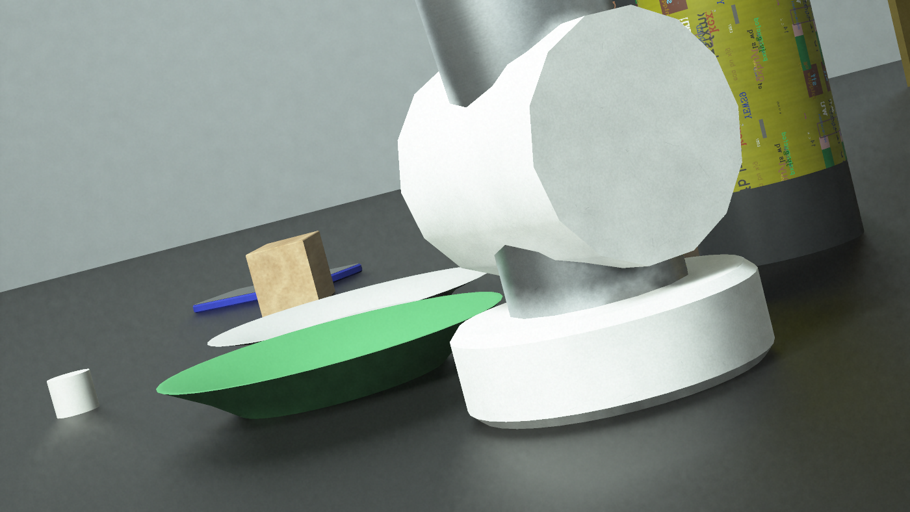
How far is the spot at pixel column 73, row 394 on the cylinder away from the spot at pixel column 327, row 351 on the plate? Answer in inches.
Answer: 7.3 inches
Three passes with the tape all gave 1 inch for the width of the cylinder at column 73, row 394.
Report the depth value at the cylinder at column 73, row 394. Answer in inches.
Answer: 34.9 inches
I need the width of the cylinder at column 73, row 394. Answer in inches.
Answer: 1 inch
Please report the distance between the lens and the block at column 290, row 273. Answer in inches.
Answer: 45.6 inches
